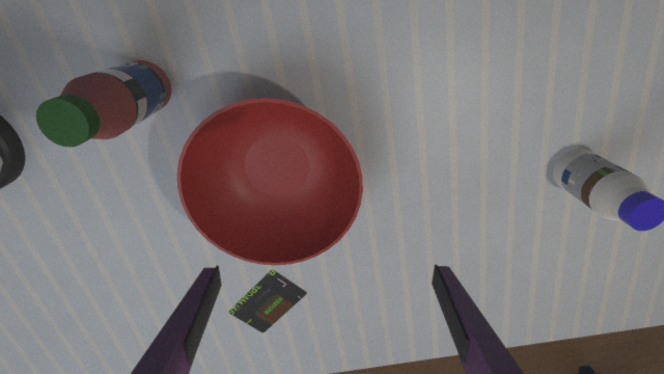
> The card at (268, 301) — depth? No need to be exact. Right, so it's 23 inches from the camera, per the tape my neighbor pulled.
23 inches
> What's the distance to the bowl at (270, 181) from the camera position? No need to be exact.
around 19 inches
